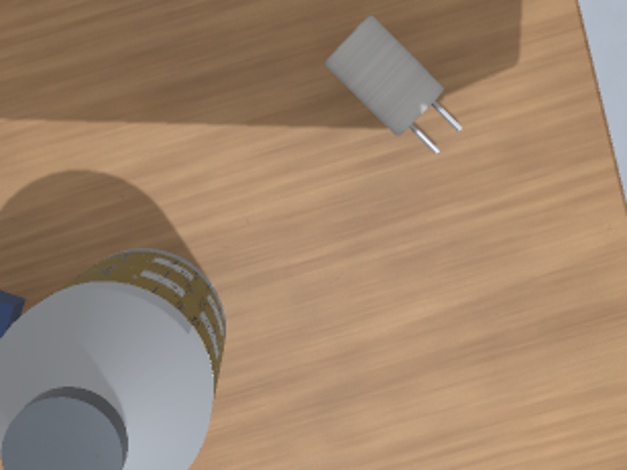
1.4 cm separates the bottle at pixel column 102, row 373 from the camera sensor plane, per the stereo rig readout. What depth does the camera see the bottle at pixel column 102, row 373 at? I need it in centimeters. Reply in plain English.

Roughly 31.9 cm. The 1.4 cm figure must have the wrong number or unit.

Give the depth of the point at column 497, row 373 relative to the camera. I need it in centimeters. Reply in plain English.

The point at column 497, row 373 sits about 51 cm away.

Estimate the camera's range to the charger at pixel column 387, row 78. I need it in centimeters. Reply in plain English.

47.9 cm, roughly.

